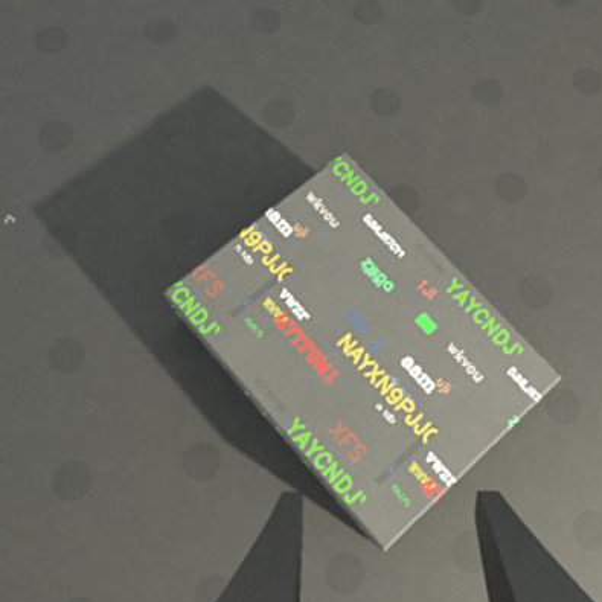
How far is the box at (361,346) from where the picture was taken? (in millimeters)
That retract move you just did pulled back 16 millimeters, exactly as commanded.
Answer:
It's 193 millimeters away.
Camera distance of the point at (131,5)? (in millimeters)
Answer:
I'd estimate 256 millimeters.
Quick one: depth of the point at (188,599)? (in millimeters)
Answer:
About 203 millimeters.
